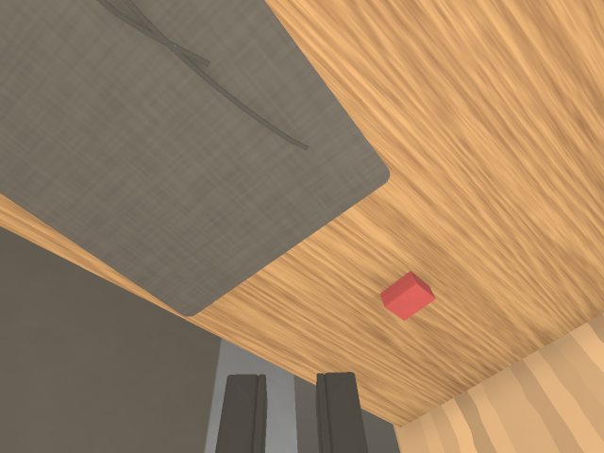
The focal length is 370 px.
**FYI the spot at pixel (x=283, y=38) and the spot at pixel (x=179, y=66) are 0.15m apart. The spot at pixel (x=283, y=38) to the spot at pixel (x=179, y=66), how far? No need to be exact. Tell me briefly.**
Between the spot at pixel (x=283, y=38) and the spot at pixel (x=179, y=66), the distance is 0.15m.

